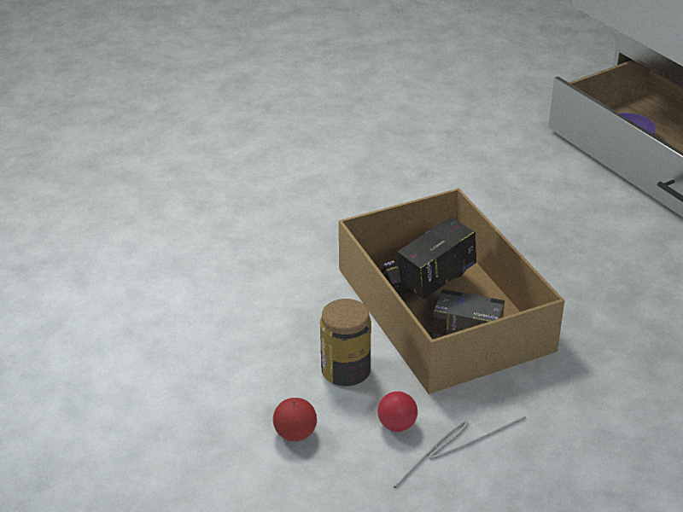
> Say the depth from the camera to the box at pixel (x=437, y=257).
1.98 meters
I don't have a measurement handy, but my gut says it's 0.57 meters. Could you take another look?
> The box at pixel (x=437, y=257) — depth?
1.98 meters
